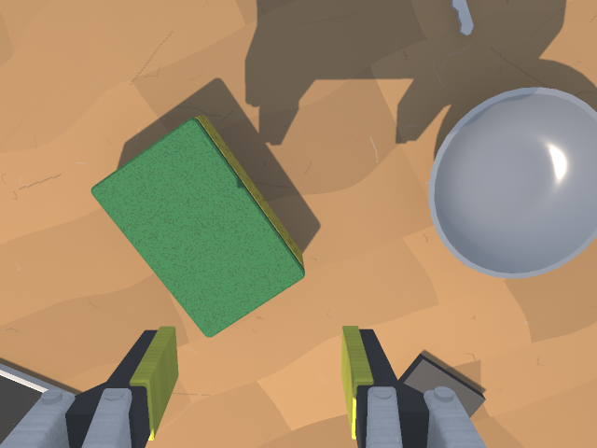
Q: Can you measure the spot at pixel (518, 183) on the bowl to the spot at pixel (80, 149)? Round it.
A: 9 inches
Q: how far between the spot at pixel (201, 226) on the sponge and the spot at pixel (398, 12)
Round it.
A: 6 inches
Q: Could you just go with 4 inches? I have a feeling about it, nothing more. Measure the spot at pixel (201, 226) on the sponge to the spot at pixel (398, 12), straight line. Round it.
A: 6 inches
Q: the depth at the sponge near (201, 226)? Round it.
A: 10 inches
